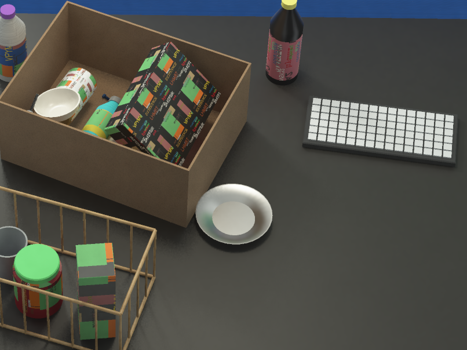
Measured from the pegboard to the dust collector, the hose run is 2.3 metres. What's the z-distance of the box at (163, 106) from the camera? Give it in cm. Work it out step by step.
Physical size ≈ 16.5 cm
Opposite edges: (131, 84), (202, 126)
Apparent size = √((202 − 131)² + (126 − 84)²) = 82 px
Focal length ≈ 1720 px
Distance from the camera = focal length × physical size ÷ apparent size = 1720 × 16.5 ÷ 82 = 346.1 cm
